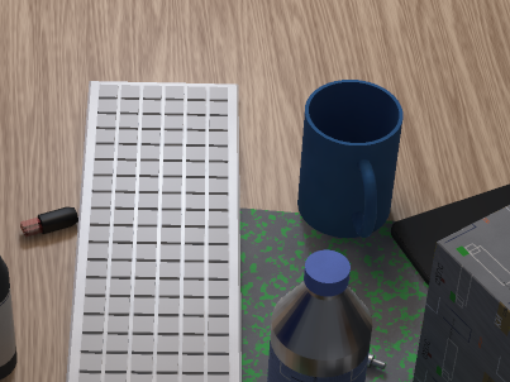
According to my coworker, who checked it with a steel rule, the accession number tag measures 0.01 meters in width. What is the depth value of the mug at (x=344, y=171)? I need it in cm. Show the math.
Actual size ≈ 7.6 cm
Endpoints: (301, 154), (397, 162)
Size in the image = √((397 − 301)² + (162 − 154)²) = 96 px
Focal length ≈ 1720 px
Distance from the camera = focal length × actual size ÷ size in the image = 1720 × 7.6 ÷ 96 = 136.2 cm
